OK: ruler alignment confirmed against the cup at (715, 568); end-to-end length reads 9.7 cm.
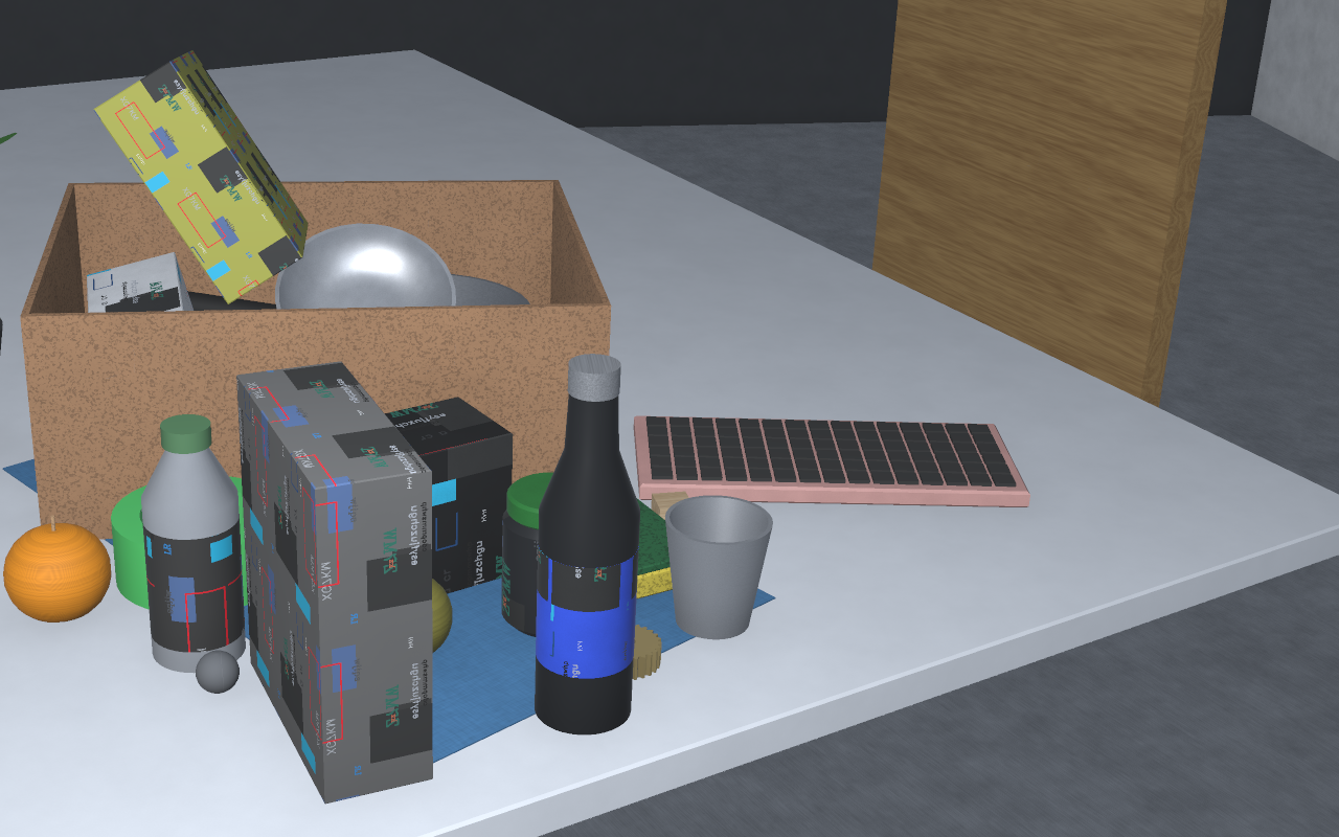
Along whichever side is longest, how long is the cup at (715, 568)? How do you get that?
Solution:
Physical size = 9.7 cm (as stated)
There's nothing to calculate: the length is 9.7 cm.
